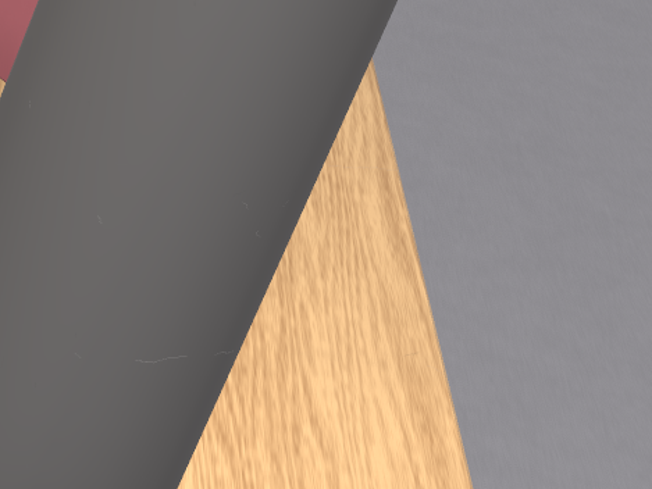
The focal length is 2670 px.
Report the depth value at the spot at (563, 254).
3336 mm.

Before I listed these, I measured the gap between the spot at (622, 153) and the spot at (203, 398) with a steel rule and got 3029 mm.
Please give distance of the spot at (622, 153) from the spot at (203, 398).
3029 mm.

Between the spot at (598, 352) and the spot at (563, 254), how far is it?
254 mm.

